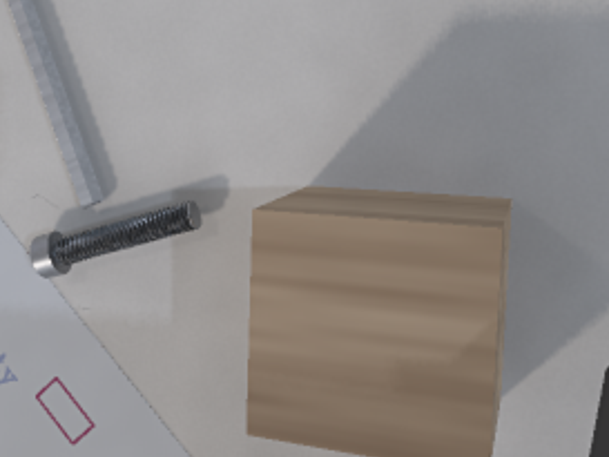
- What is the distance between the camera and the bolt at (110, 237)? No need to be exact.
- 7 inches
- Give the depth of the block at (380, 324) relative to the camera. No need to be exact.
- 5 inches
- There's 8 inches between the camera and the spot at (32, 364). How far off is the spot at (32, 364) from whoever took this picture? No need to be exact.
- 8 inches
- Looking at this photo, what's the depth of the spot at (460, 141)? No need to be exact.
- 7 inches
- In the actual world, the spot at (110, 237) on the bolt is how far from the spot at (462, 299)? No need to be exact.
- 3 inches
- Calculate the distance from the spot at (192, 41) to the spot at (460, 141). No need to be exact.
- 2 inches
